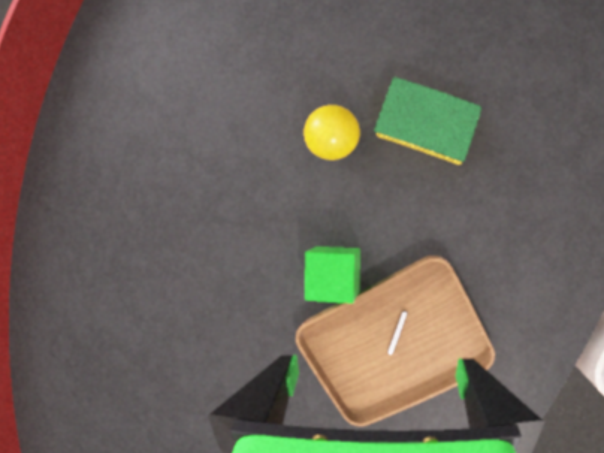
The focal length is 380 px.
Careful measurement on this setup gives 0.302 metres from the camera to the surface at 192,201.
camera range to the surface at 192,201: 0.302 metres
